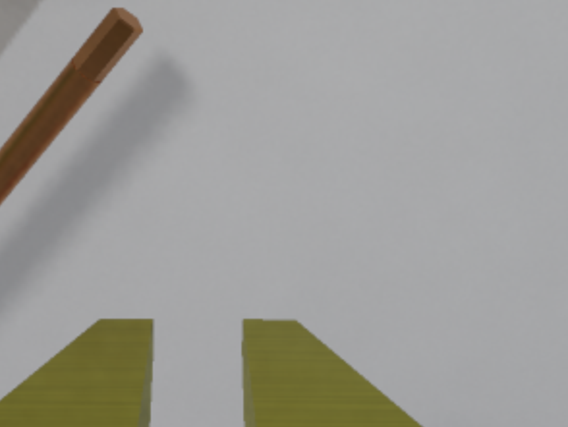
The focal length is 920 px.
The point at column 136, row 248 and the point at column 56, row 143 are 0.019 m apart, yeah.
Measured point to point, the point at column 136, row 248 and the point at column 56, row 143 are 0.019 m apart.
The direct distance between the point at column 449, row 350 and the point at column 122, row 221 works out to 0.052 m.
